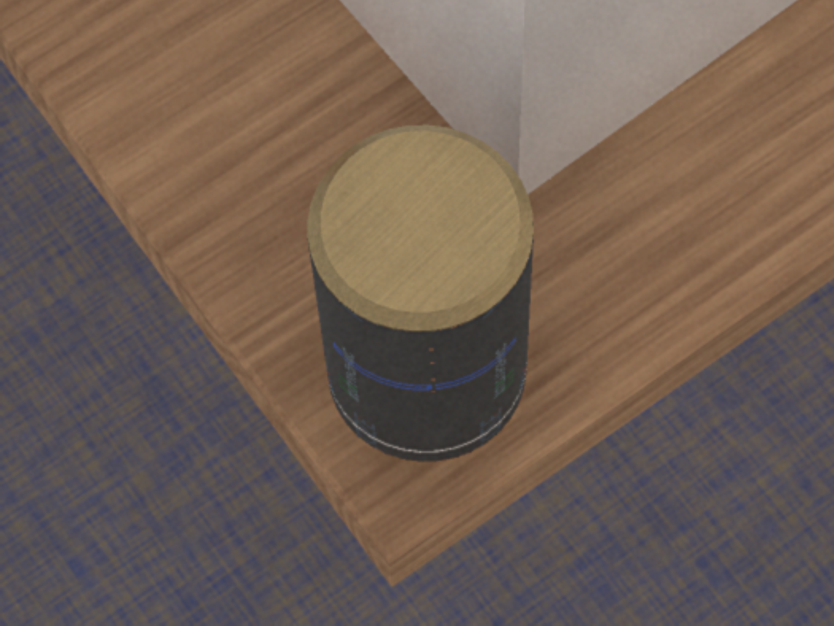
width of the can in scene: 0.063 m
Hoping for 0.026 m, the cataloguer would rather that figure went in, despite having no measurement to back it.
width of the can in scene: 0.063 m
